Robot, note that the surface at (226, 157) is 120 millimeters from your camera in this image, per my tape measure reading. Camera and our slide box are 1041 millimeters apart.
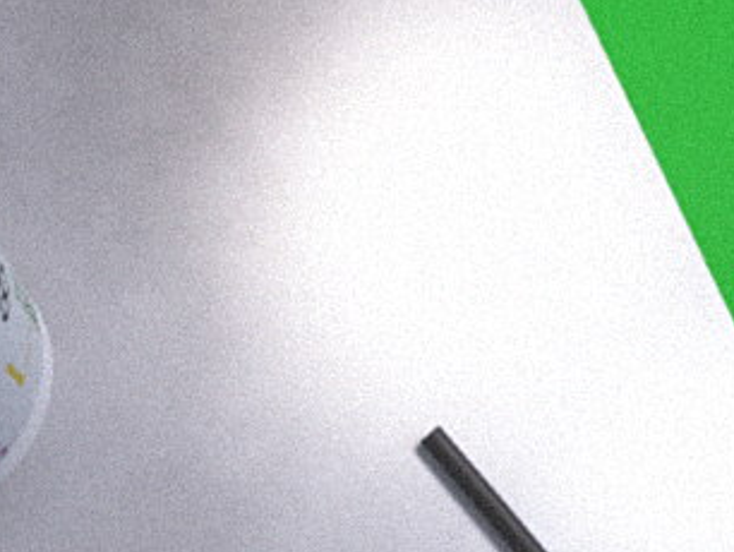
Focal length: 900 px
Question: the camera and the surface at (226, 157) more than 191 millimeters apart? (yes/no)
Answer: no

